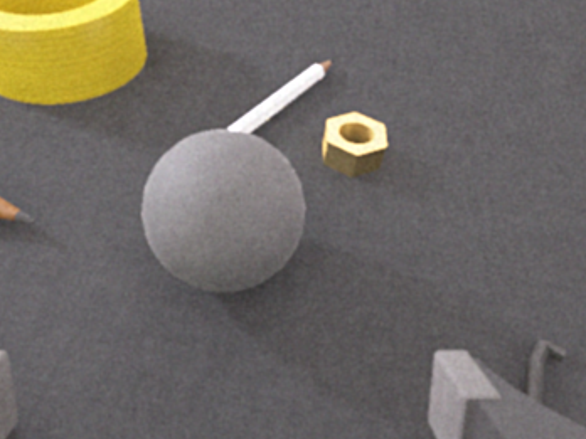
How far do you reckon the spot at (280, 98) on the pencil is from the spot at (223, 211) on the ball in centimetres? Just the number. 15
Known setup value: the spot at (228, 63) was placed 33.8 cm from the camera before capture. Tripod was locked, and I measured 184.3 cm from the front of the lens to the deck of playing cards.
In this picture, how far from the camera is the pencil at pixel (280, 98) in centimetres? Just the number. 29.8
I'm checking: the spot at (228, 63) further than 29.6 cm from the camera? Yes
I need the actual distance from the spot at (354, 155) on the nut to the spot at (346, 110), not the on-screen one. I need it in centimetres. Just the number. 6.5
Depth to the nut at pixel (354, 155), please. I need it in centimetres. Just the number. 25.8
